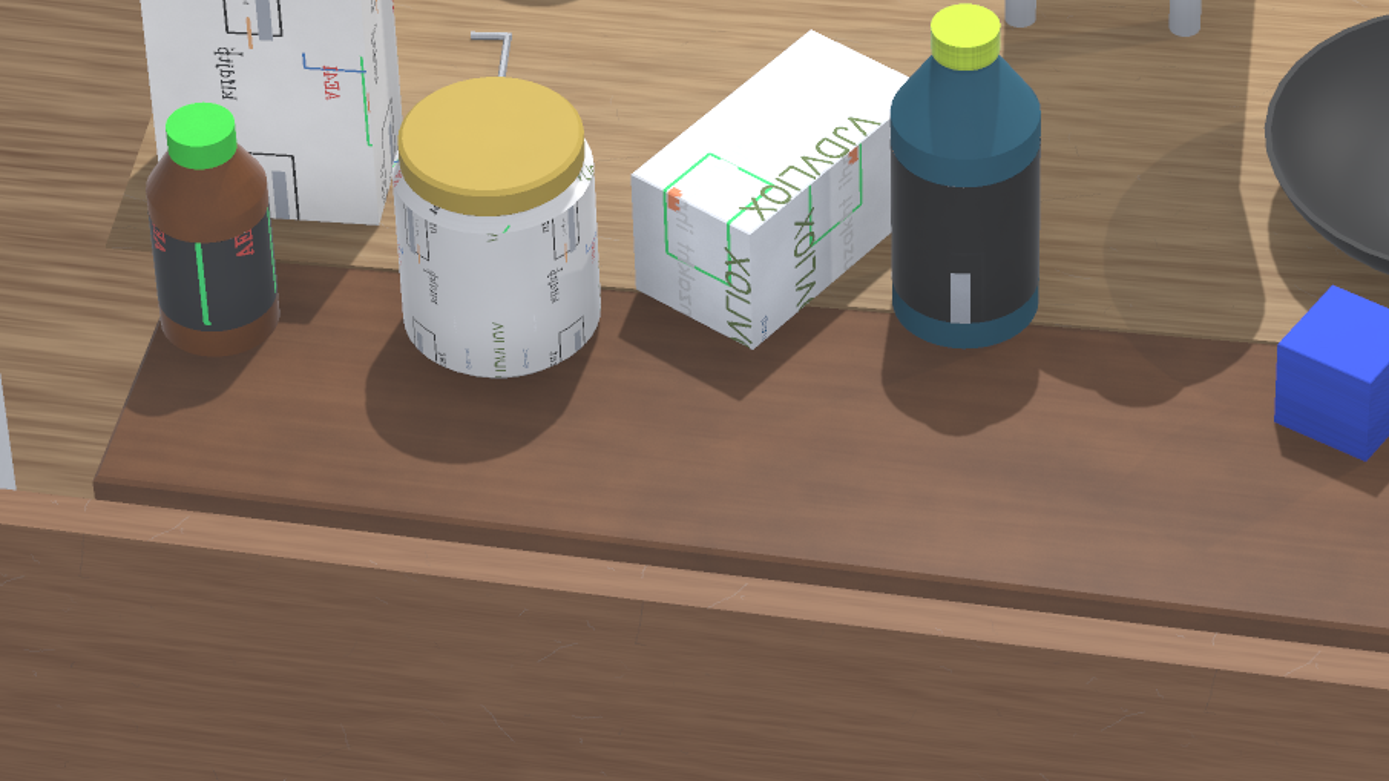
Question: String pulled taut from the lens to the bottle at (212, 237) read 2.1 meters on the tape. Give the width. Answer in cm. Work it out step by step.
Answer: Depth = 210.0 cm (as stated)
Edge pixels: (150, 235), (270, 223)
Size in the image = √((270 − 150)² + (235 − 223)²) = 121 px
Focal length ≈ 6080 px
True size = depth × size in the image / focal length = 210.0 × 121 / 6080 = 4.2 cm
